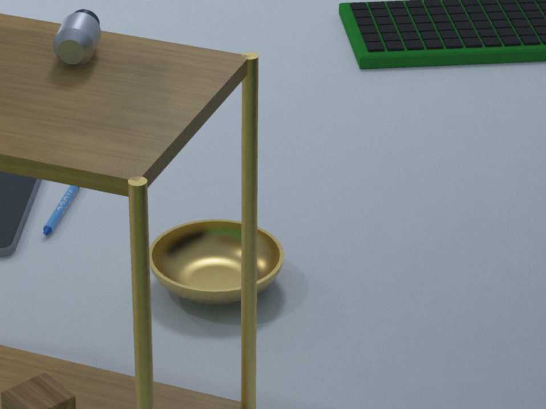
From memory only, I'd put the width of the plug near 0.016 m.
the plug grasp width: 0.024 m.
